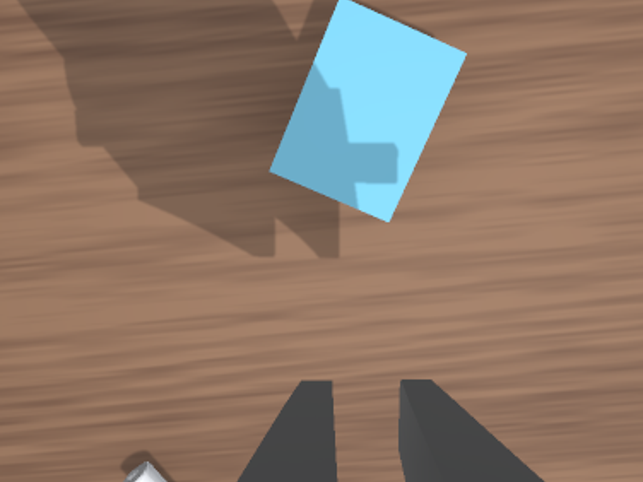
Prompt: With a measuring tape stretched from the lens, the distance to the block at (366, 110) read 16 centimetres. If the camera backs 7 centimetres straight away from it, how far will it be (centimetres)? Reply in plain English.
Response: That would be 23 centimetres.

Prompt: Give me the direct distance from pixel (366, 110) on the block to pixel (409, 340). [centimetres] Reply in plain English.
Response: The Euclidean distance from pixel (366, 110) on the block to pixel (409, 340) measures 9 centimetres.

